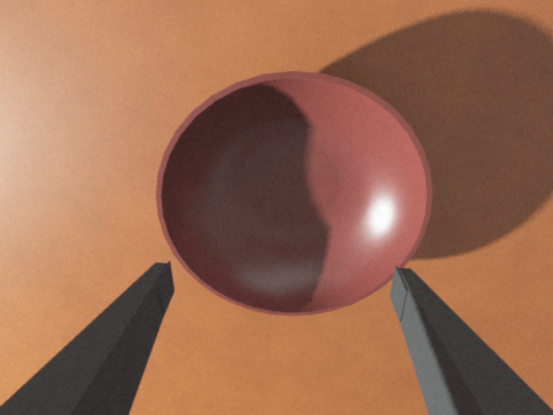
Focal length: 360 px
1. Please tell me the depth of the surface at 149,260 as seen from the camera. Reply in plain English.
Around 10.8 in.
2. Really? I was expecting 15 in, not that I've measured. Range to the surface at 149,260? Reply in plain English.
10.8 in from the camera.
